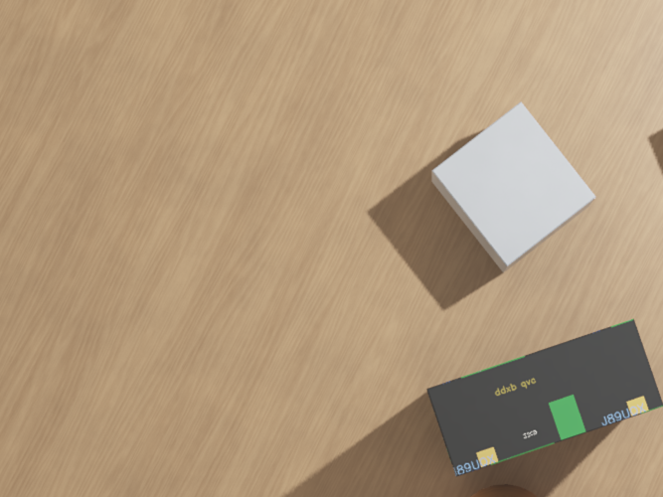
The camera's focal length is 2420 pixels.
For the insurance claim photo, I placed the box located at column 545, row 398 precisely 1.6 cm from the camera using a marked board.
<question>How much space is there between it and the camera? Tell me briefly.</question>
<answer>It looks closer to 1.58 m, so I'd double-check that 1.6 cm.</answer>
